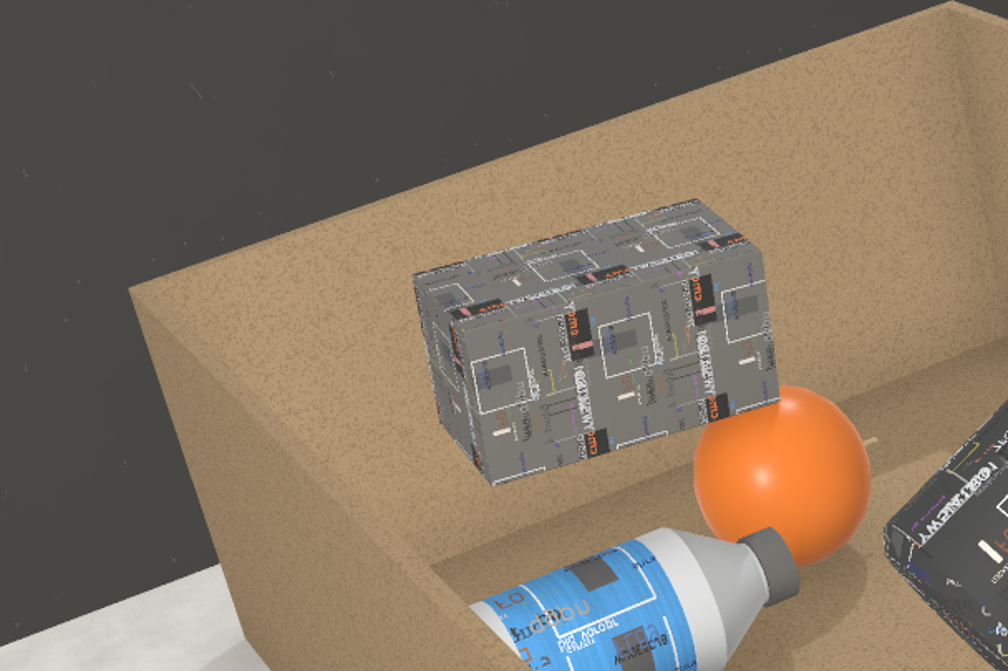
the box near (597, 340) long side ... 14.1 centimetres
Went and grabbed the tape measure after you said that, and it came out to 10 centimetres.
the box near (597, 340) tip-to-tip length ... 10 centimetres
